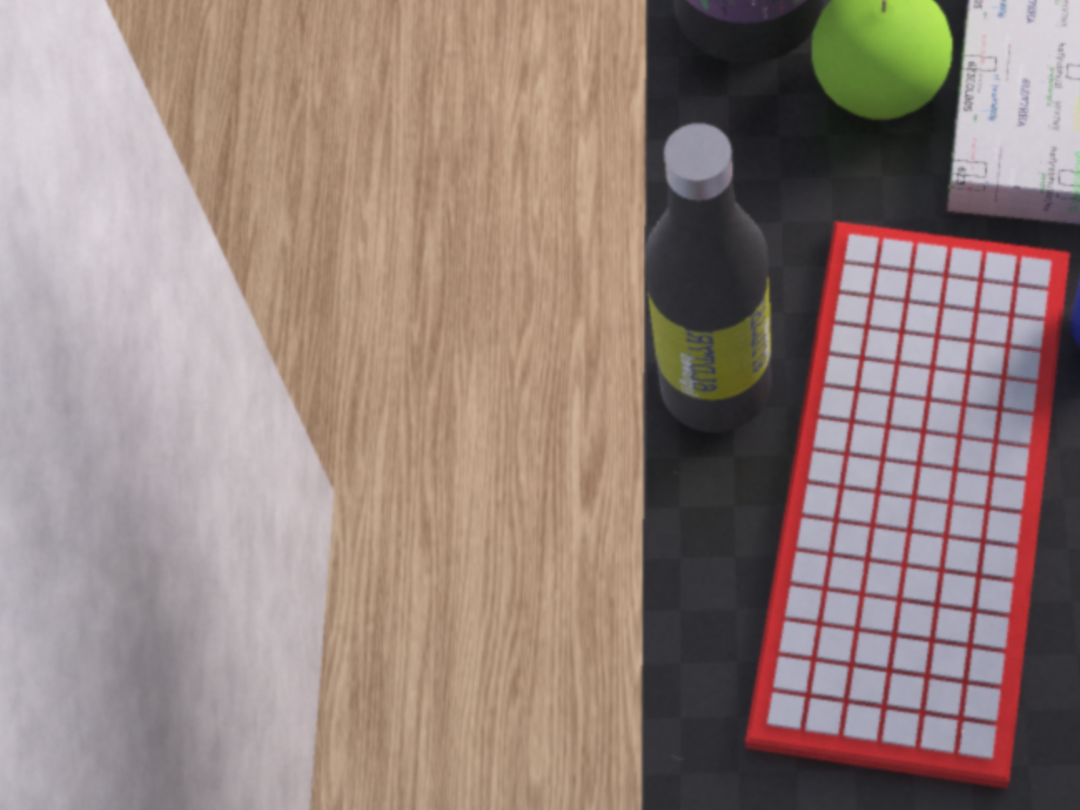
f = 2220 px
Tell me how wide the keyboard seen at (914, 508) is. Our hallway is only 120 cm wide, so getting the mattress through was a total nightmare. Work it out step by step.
Distance ≈ 114.7 cm
Edges: (790, 482), (1037, 520)
Apparent span = sqrt((1037 - 790)^2 + (520 - 482)^2) = 250 px
Real span = distance * apparent span / focal length = 114.7 * 250 / 2220 = 12.9 cm
